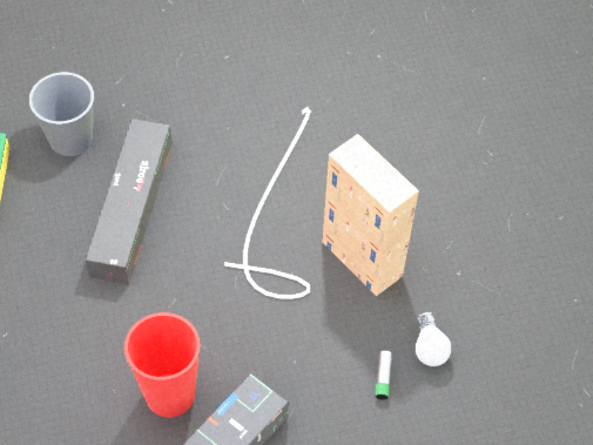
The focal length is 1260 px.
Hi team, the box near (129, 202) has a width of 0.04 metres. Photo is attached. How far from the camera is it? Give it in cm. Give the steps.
Actual span = 4.0 cm (as stated)
Edges: (106, 194), (151, 208)
Span in the image = √((151 - 106)² + (208 - 194)²) = 47 px
Depth = focal length · actual span / span in the image = 1260 · 4.0 / 47 = 107.2 cm
